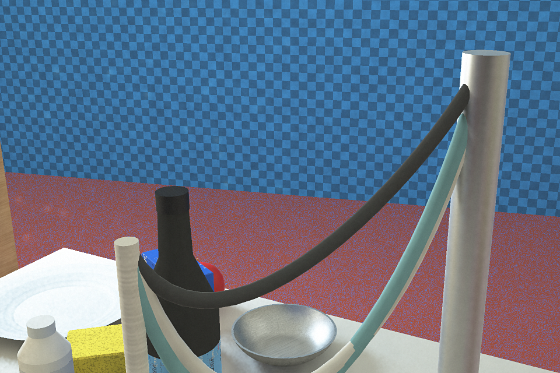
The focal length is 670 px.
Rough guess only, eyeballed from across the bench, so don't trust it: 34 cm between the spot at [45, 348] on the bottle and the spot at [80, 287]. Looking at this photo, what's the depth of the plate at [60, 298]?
103.3 cm.
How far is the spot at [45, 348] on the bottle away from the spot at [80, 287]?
34.7 cm.
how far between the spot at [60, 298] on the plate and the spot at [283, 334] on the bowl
36.3 cm.
